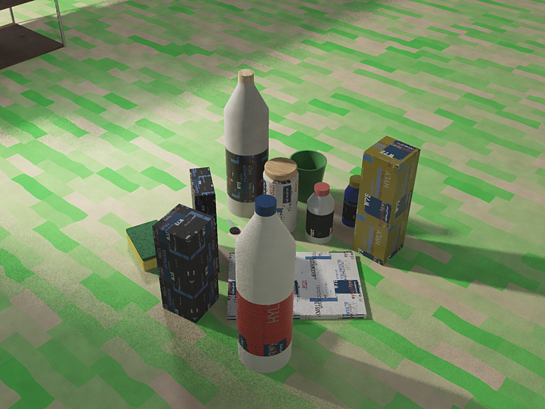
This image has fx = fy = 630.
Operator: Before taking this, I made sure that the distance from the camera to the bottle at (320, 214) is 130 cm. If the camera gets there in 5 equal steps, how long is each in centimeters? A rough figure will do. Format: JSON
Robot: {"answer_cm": 26}
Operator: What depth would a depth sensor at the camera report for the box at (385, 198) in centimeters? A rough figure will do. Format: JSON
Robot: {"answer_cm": 120}
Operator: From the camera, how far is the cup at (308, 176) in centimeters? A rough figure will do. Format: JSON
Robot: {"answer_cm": 140}
